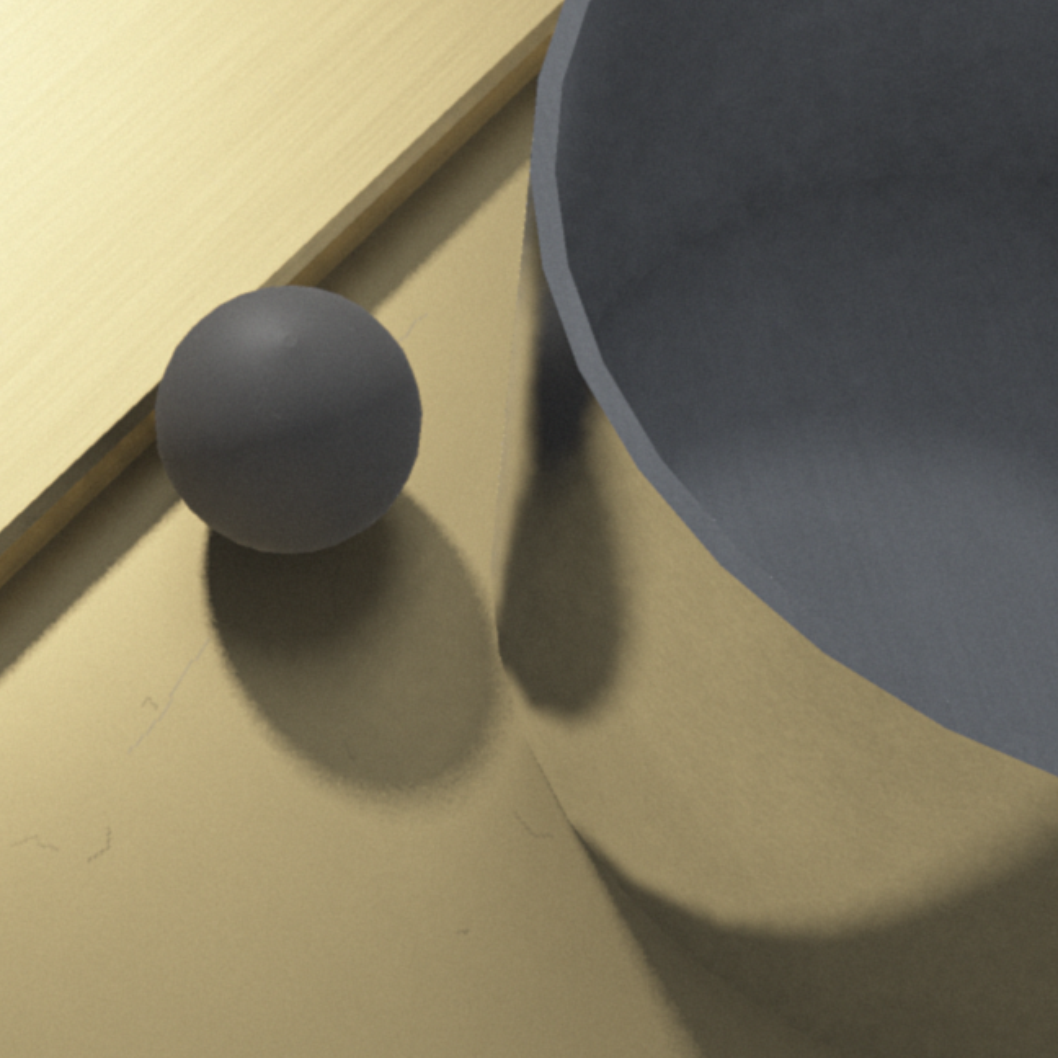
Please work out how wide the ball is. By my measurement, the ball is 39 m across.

Roughly 39 mm. The 39 m figure must have the wrong number or unit.

